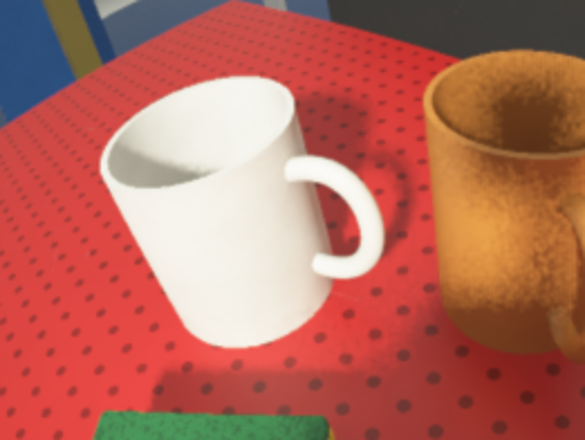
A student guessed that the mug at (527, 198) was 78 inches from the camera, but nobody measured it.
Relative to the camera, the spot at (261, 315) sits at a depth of 11 inches.
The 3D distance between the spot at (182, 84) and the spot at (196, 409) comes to 14 inches.
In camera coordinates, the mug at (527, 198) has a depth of 7 inches.
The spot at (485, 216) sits 8 inches from the camera.
